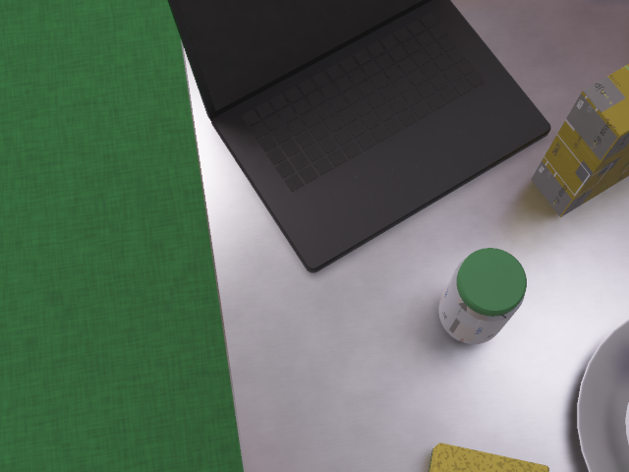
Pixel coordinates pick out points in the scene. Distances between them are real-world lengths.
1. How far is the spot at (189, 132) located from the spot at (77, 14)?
It comes to 0.402 m.
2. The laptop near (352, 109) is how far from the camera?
It's about 0.993 m away.
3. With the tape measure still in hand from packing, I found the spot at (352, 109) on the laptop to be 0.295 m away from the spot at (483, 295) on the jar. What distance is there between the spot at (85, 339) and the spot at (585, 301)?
I get 1.072 m.
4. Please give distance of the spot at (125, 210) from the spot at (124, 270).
Straight line: 0.13 m.
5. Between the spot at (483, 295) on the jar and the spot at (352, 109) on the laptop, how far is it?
That's given as 0.295 m.
